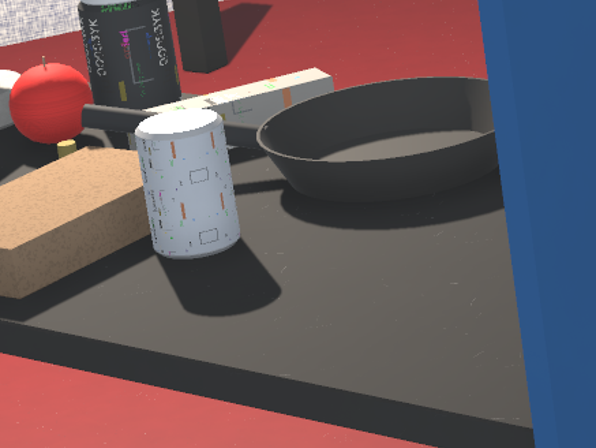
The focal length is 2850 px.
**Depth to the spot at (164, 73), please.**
about 278cm

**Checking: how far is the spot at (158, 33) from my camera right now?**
about 277cm

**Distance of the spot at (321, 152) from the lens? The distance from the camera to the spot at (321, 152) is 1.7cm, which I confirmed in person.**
1.7cm can't be right. It looks like about 258cm.

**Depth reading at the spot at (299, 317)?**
about 220cm

